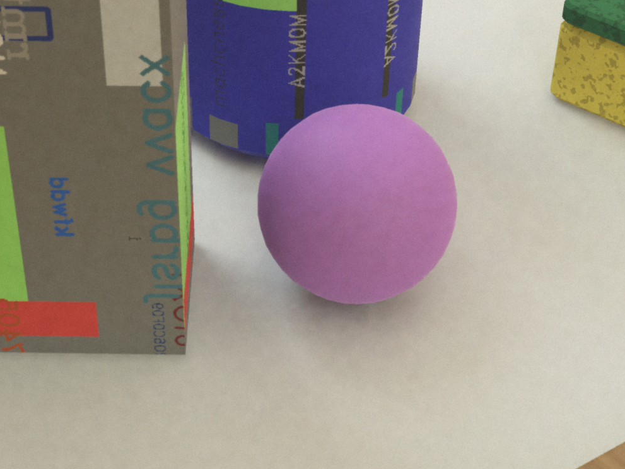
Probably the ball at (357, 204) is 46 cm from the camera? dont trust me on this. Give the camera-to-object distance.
The ball at (357, 204) sits 31 cm from the camera.
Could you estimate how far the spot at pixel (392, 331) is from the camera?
In camera coordinates, the spot at pixel (392, 331) has a depth of 33.4 cm.
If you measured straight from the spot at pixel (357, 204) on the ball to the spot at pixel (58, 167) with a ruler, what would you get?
Straight-line distance, the spot at pixel (357, 204) on the ball to the spot at pixel (58, 167): 6.4 cm.
